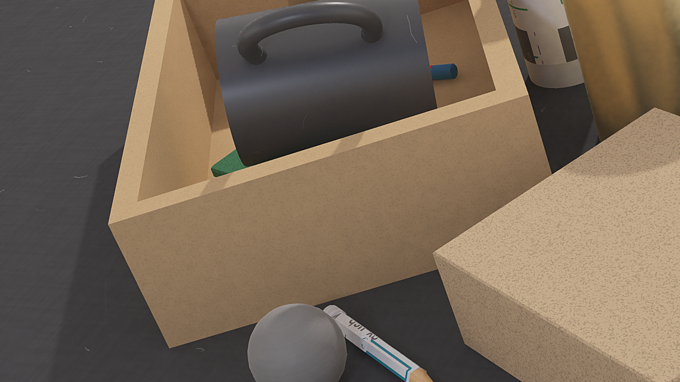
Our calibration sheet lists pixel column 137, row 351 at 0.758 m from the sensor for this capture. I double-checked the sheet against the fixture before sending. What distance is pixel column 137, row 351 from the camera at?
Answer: You said it's 0.758 m.
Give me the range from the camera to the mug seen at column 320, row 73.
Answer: 0.738 m from the camera.
